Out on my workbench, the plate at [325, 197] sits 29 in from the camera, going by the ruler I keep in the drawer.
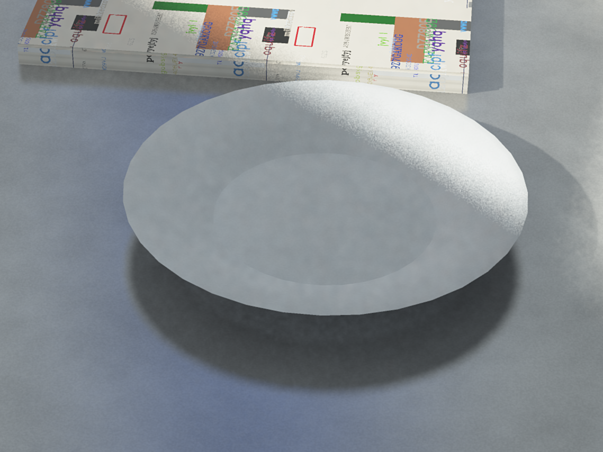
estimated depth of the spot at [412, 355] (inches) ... 26.1
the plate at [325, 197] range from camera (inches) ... 29
